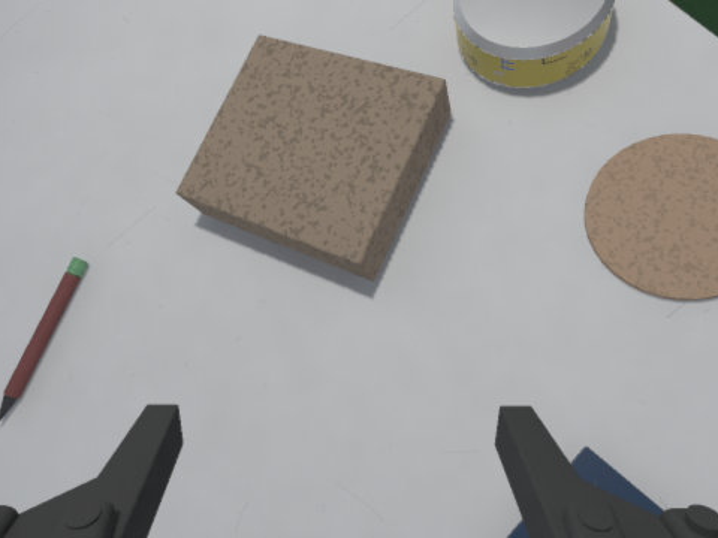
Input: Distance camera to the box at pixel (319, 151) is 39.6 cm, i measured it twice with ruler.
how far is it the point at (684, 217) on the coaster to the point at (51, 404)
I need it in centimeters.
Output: 47.5 centimeters
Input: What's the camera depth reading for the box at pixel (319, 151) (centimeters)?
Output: 39.6 centimeters
